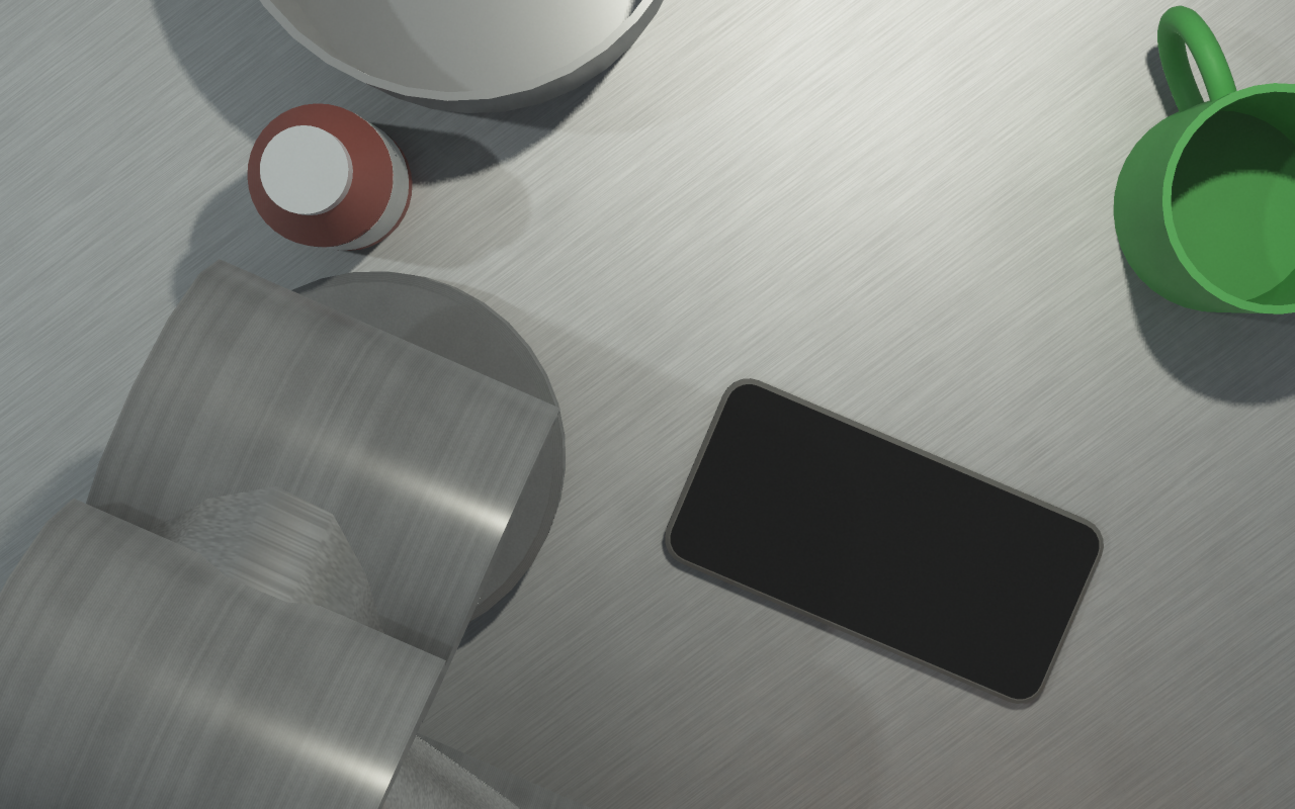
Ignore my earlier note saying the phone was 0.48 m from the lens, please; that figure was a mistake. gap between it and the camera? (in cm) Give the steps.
Physical span ≈ 15.8 cm
Edges: (695, 461), (1072, 621)
Apparent span = √((1072 - 695)² + (621 - 461)²) = 410 px
Focal length ≈ 2500 px
Distance from the camera = focal length · physical span / apparent span = 2500 · 15.8 / 410 = 96.3 cm
